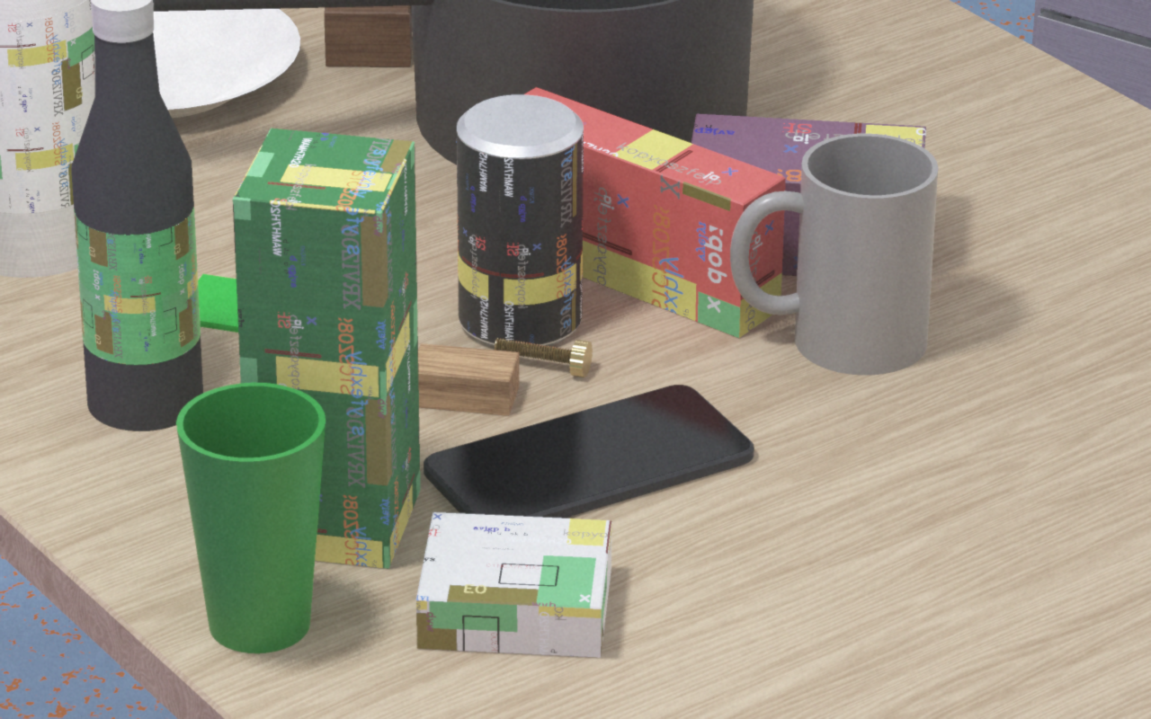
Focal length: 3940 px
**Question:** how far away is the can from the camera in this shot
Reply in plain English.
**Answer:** Roughly 6.7 ft from the viewpoint.

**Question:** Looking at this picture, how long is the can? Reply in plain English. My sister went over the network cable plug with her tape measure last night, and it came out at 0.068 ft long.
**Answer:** I'd put the can at 0.4 ft.

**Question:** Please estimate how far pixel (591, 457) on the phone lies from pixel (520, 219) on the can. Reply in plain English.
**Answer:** That's roughly 0.5 ft.

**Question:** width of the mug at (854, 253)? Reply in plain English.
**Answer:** Approximately 0.3 ft.

